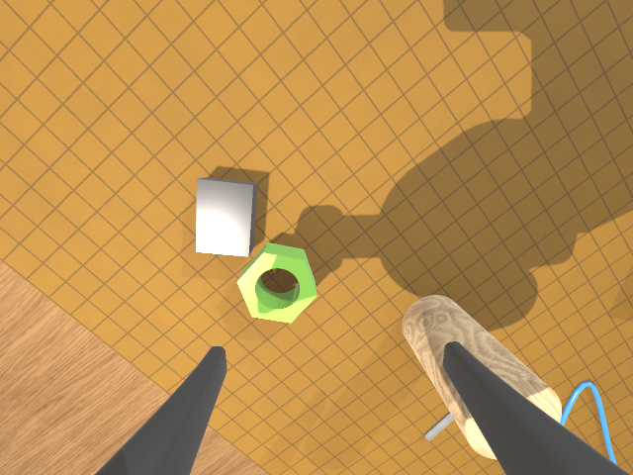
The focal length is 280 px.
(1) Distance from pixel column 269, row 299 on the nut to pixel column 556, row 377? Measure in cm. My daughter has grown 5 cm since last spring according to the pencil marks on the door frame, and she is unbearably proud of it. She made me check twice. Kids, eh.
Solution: About 21.7 cm apart.
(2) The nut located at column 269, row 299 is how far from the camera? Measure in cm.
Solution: Somewhere near 16.6 cm.
